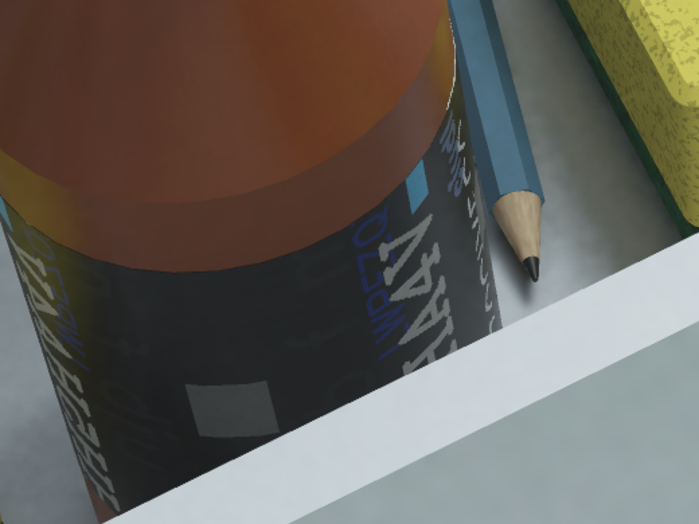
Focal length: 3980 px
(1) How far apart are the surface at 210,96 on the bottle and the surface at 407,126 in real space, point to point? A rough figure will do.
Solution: 3 centimeters.
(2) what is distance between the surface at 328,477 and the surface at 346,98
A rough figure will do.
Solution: 4 centimeters.
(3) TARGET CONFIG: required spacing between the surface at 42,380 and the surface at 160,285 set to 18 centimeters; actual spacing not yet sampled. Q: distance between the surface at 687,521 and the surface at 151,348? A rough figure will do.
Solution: 7 centimeters.
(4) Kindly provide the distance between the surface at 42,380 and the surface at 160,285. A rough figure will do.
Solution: 9 centimeters.
